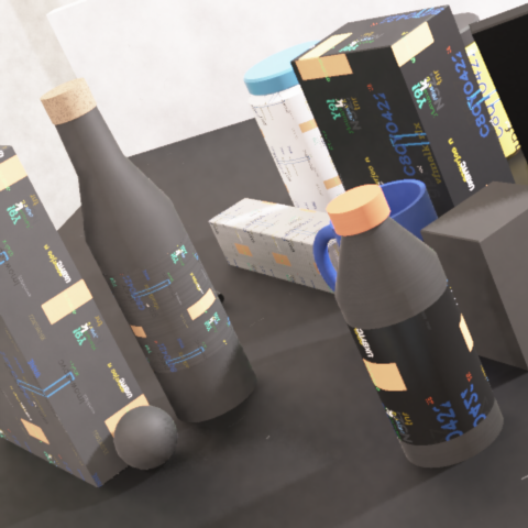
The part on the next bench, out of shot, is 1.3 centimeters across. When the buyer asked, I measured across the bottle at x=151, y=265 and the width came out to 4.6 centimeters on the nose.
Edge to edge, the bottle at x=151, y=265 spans 4.6 centimeters.
